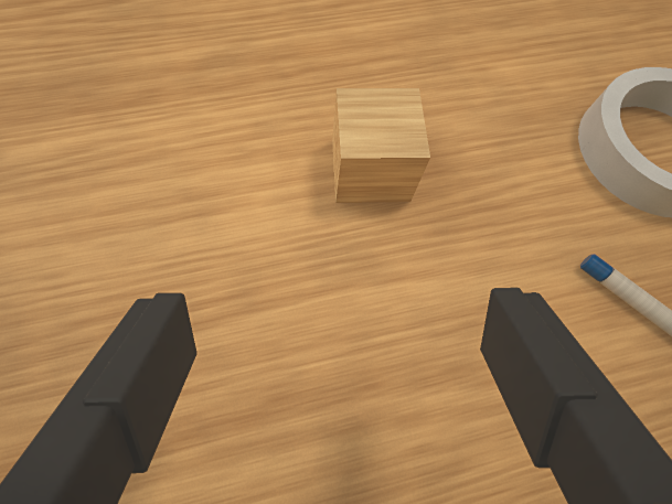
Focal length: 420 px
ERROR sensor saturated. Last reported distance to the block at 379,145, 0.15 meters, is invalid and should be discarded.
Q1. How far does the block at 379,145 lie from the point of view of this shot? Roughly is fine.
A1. 0.21 meters

